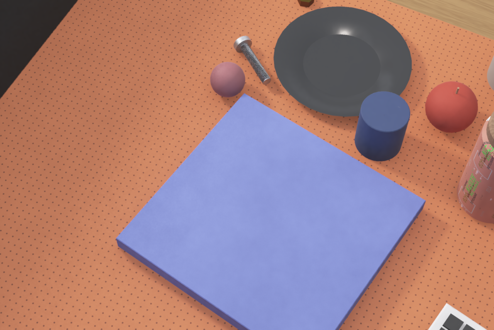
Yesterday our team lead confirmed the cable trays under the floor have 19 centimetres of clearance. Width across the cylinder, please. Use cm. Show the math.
Distance ≈ 99.3 cm
Endpoints: (358, 121), (405, 131)
Apparent span = √((405 - 358)² + (131 - 121)²) = 48 px
Focal length ≈ 880 px
Actual span = distance × apparent span / focal length = 99.3 × 48 / 880 = 5.4 cm
